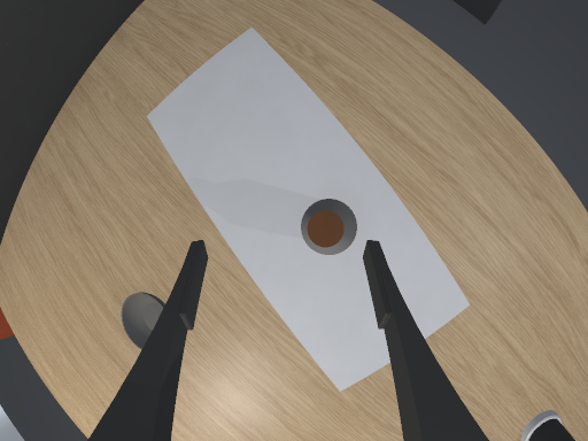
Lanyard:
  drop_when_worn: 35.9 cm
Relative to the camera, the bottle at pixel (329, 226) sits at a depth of 24.3 cm.
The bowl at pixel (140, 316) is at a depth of 46.4 cm.
